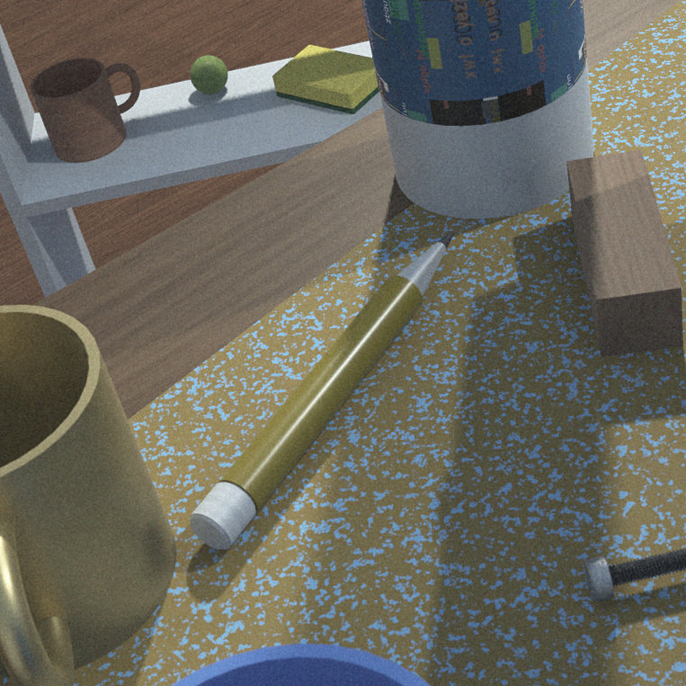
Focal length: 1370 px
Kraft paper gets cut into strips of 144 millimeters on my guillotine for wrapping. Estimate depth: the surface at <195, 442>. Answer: 439 millimeters
